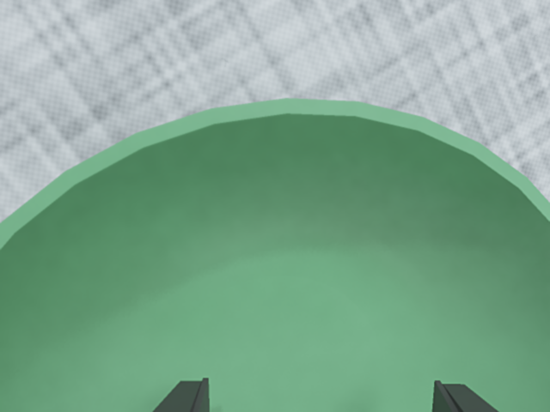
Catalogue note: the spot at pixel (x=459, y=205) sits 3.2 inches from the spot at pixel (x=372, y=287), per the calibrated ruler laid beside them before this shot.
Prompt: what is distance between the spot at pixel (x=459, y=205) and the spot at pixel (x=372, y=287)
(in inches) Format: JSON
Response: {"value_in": 3.2}

